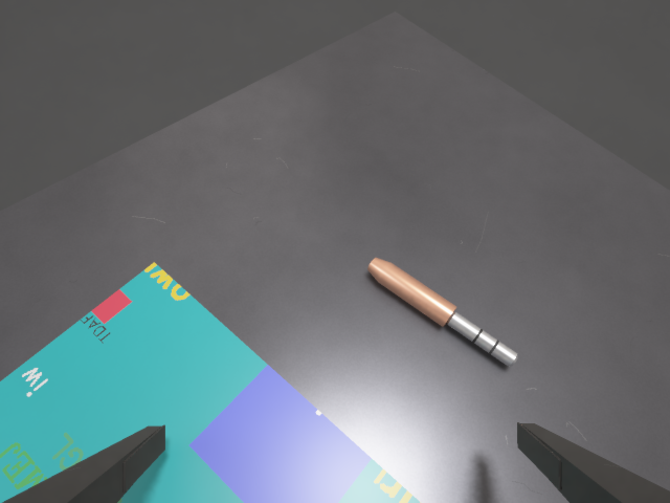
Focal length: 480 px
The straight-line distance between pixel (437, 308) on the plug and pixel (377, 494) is 7 cm.
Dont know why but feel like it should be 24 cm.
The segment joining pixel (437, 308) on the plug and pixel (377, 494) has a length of 7 cm.
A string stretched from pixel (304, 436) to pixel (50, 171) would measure 18 cm.
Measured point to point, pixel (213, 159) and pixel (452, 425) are 17 cm apart.
